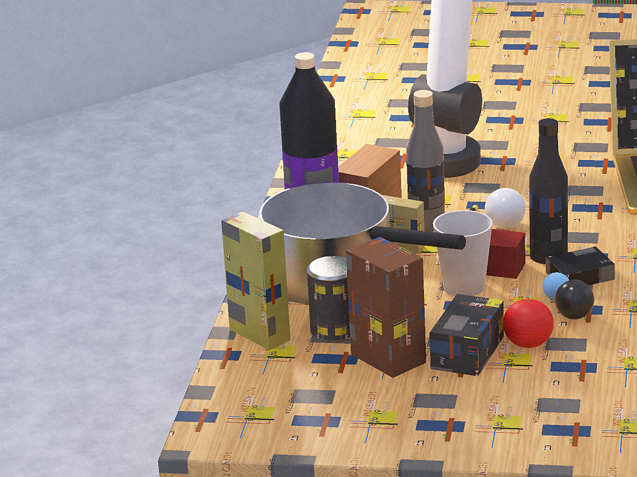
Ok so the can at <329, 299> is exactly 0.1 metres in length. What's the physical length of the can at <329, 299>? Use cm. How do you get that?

True size ~ 10.0 cm (your figure)
No estimate is needed, so the answer is 10.0 cm.
